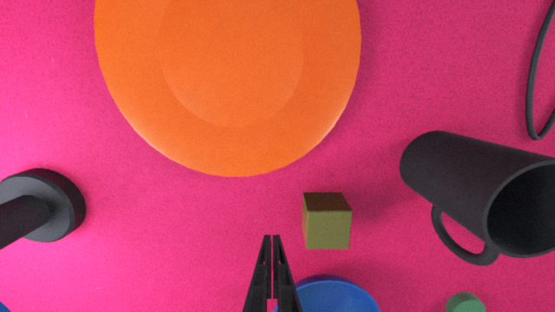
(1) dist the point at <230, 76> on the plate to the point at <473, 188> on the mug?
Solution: 9.1 inches
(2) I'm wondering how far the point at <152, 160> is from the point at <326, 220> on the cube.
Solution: 8.2 inches
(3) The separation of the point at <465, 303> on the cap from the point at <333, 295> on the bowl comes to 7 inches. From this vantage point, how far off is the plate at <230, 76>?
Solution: 9.4 inches
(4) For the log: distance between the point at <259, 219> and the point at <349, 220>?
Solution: 4.4 inches
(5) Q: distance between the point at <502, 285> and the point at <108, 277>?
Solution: 21.4 inches
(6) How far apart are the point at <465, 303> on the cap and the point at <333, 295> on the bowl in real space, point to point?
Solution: 7 inches
